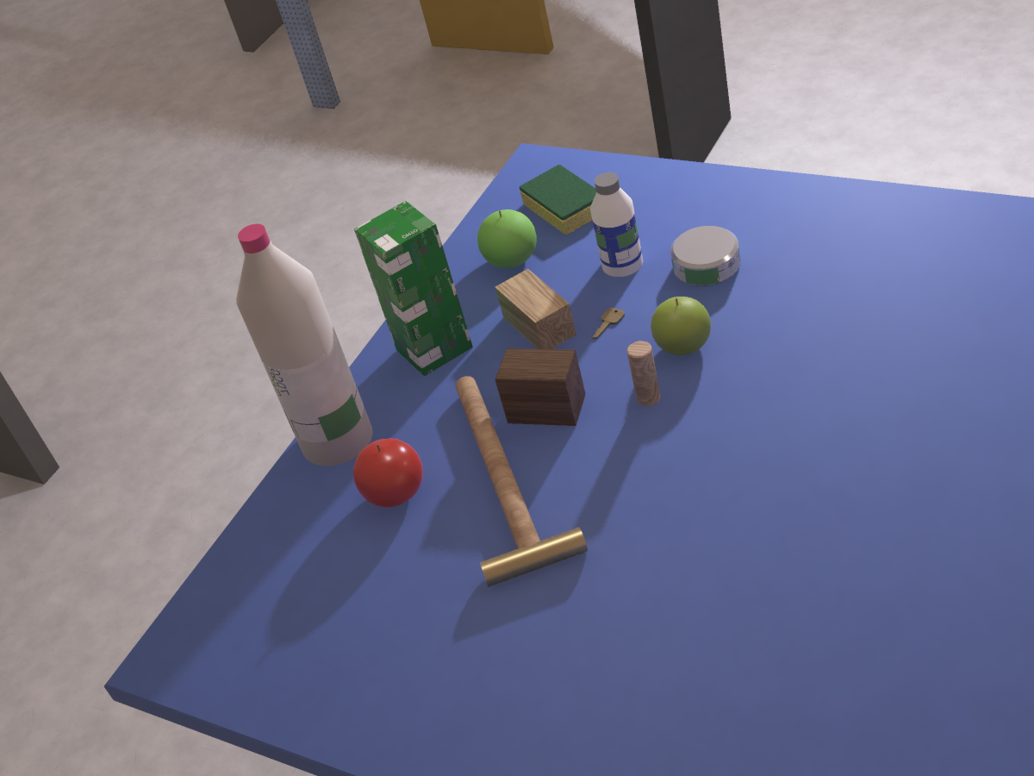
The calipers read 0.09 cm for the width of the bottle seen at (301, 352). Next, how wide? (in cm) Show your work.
0.09 cm can't be right, so I'll go by the picture.
Distance from the camera: about 151.1 cm
Opposite edges: (261, 359), (333, 328)
Span in the image = sqrt((333 - 261)^2 + (359 - 328)^2) = 78 px
Focal length: about 1370 px
Real span = distance from the camera * span in the image / focal length = 151.1 * 78 / 1370 = 8.6 cm
